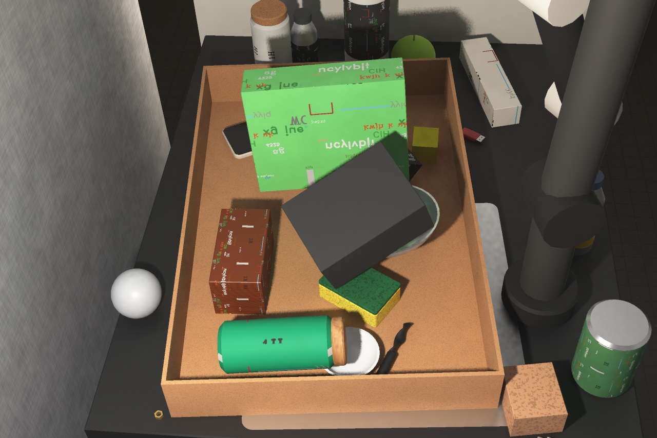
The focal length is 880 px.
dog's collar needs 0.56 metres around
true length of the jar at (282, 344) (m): 0.15
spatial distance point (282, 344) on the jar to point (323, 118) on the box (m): 0.32
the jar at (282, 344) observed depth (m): 1.06
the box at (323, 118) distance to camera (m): 1.18
